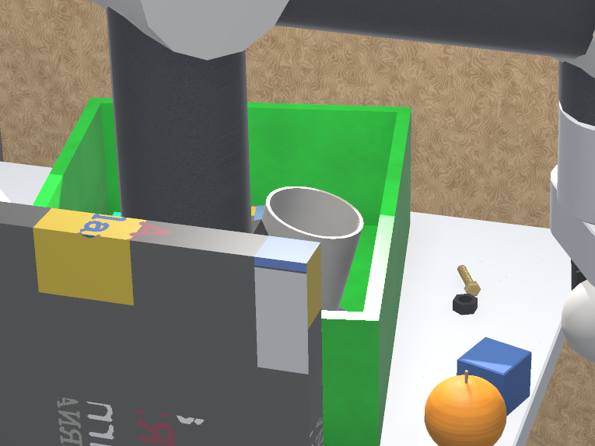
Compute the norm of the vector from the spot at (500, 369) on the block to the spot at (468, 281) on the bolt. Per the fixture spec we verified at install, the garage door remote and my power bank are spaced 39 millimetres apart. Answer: 209 millimetres
